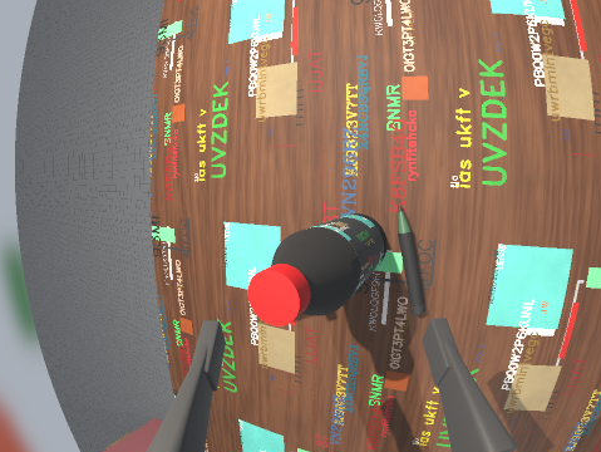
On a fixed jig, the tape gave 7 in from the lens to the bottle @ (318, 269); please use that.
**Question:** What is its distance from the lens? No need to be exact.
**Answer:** 7 in

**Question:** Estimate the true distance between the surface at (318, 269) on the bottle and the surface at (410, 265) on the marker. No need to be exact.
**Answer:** 5 in

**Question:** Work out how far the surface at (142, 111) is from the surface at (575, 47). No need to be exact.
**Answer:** 79 in

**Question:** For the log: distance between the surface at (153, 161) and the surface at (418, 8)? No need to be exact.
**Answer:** 14 in

